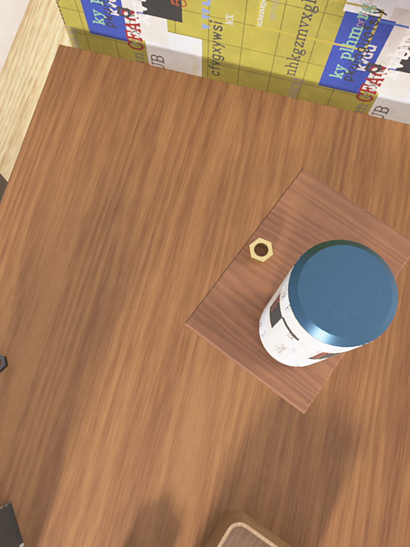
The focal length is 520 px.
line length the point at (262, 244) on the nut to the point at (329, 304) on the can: 5.8 inches
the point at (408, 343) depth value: 24.9 inches
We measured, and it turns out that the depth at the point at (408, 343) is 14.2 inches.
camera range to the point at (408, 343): 14.2 inches
